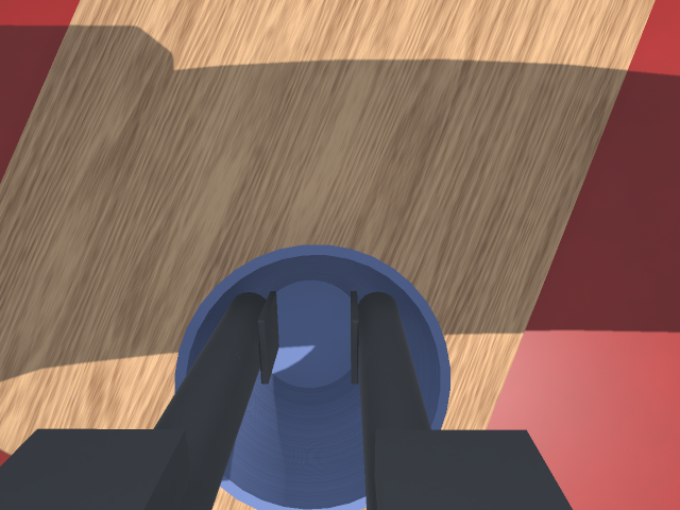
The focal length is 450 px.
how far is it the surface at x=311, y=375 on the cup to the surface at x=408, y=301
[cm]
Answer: 8.7cm
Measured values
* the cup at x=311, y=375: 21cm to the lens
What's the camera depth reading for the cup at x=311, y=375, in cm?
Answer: 21cm
